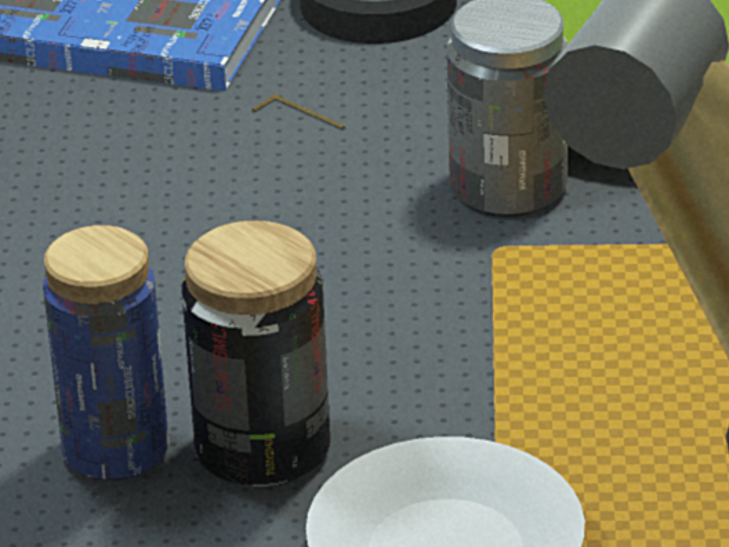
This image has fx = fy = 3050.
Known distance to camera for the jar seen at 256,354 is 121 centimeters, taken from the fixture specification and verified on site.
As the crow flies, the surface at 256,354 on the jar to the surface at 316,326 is 3 centimeters.
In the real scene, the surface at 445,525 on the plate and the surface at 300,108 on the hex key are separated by 32 centimeters, point to point.
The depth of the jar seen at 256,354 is 121 centimeters.
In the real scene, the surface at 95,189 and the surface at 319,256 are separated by 12 centimeters, point to point.
